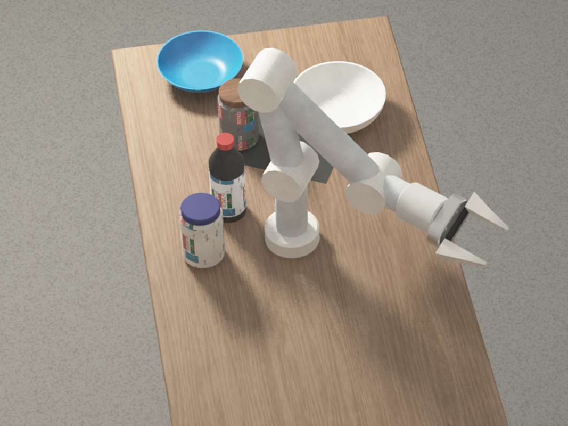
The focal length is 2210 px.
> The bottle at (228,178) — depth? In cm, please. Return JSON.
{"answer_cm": 384}
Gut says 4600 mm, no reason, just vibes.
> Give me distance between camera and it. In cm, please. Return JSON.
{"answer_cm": 384}
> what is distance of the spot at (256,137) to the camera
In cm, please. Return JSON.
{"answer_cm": 404}
